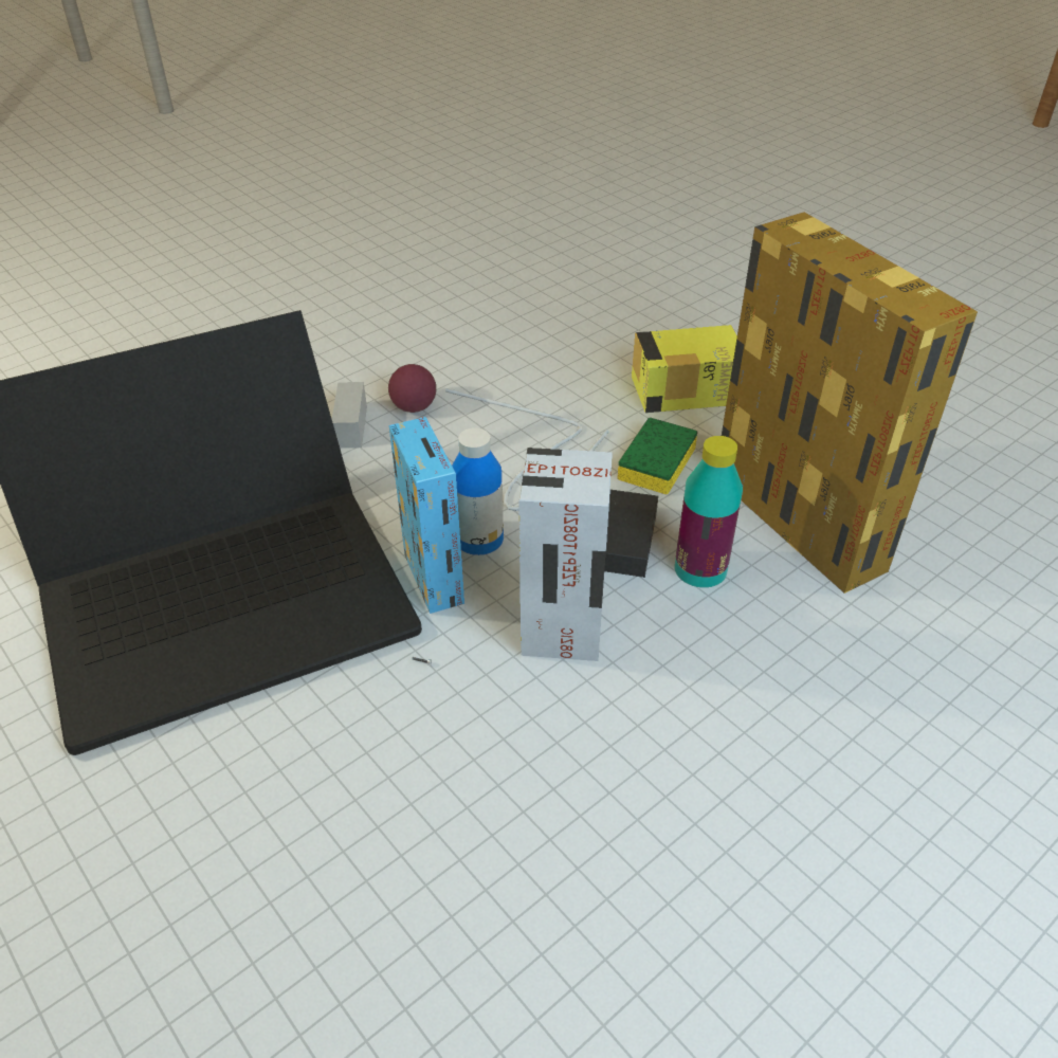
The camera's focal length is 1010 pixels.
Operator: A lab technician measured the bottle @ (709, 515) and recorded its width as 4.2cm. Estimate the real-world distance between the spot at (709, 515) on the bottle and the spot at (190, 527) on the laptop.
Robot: 42.4cm
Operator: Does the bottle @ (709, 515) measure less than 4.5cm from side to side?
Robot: Yes
